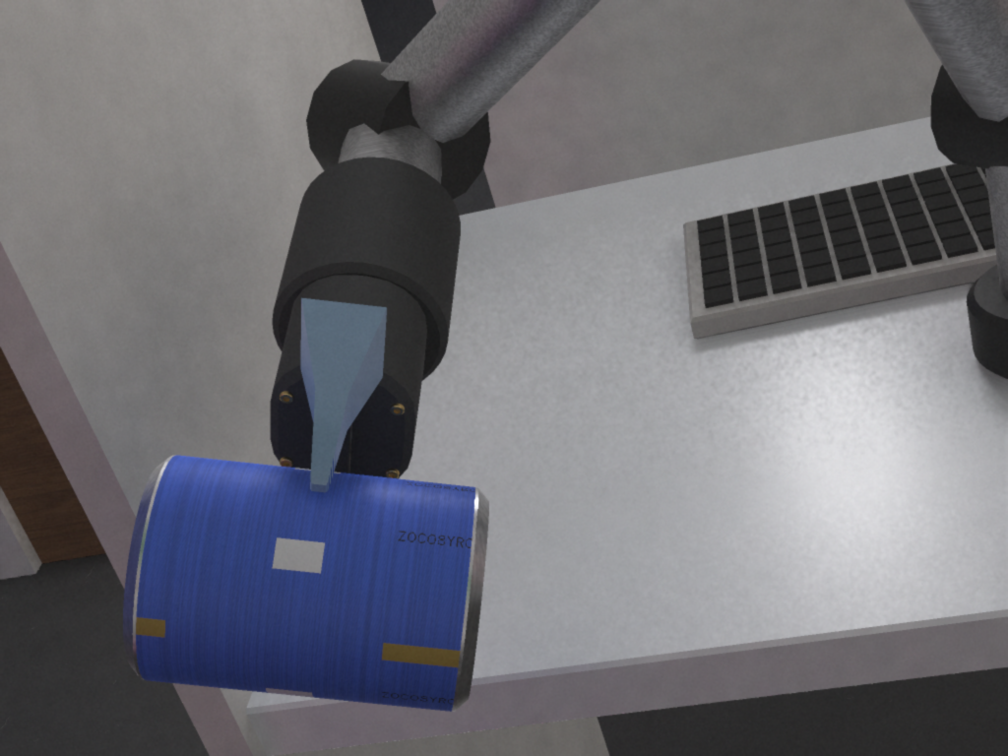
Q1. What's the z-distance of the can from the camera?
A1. 0.45 m

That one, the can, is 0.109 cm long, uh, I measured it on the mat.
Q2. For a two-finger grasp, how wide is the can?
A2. 0.065 m

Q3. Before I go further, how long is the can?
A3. Roughly 0.109 m. The 0.109 cm figure must have the wrong number or unit.

